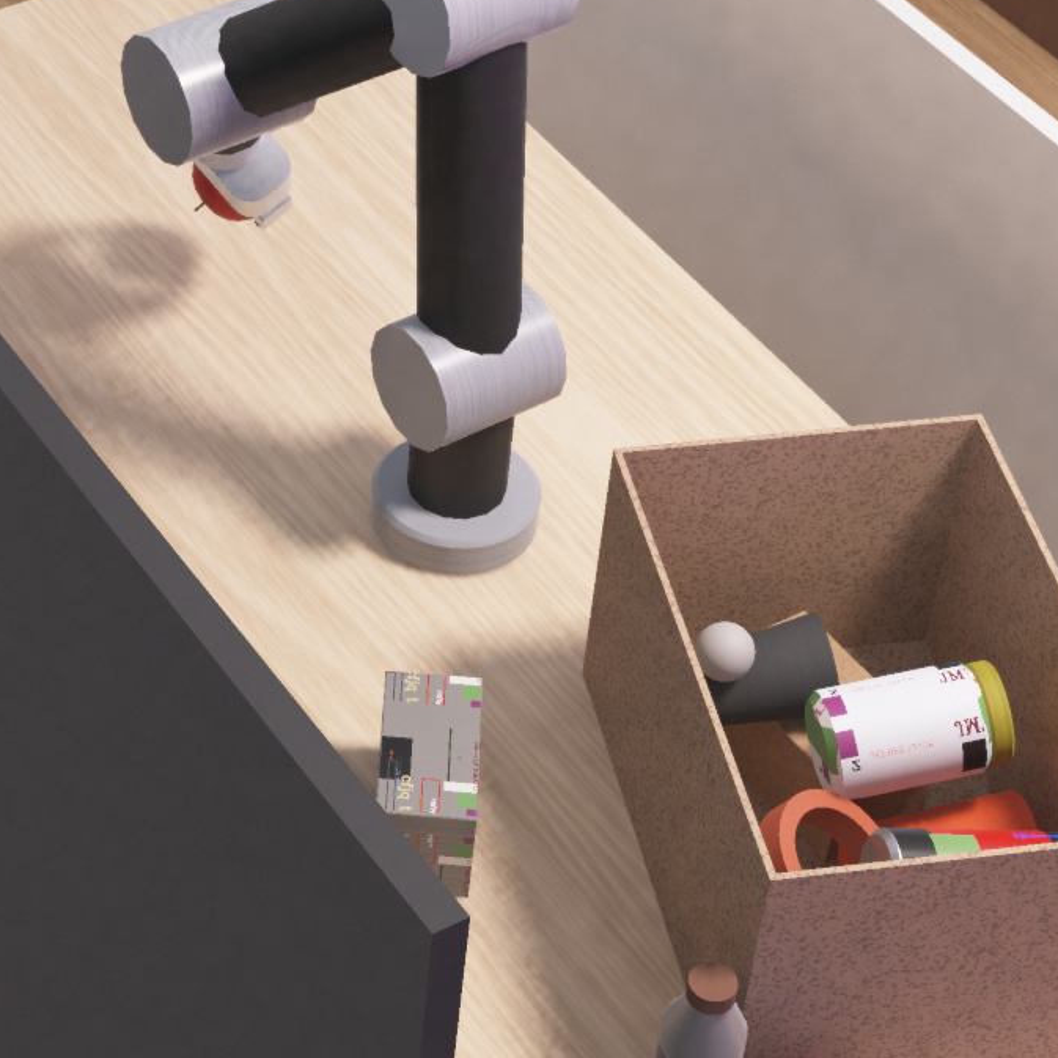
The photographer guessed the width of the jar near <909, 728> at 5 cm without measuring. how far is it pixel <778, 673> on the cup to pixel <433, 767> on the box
My estimate is 24 cm.
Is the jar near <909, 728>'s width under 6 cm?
no
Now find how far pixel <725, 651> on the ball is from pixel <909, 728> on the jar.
Approximately 13 cm.
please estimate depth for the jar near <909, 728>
Approximately 208 cm.
